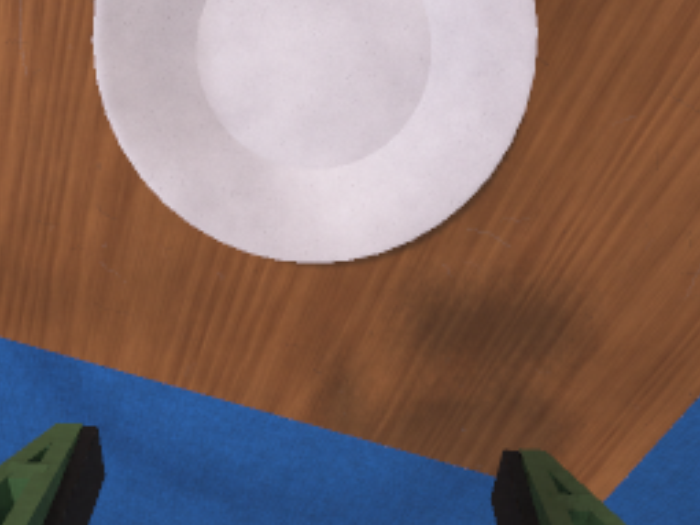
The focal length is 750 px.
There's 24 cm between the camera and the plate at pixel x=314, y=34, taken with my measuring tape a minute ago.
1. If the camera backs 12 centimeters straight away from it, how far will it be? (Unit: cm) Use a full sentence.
That would be 36 centimeters.
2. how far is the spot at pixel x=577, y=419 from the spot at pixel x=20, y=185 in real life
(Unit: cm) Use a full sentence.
A straight line from the spot at pixel x=20, y=185 to the spot at pixel x=577, y=419 would be 24.5 centimeters long.
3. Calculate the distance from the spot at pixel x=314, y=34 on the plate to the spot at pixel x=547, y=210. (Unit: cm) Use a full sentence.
Going straight from the spot at pixel x=314, y=34 on the plate to the spot at pixel x=547, y=210 covers 10.3 centimeters.
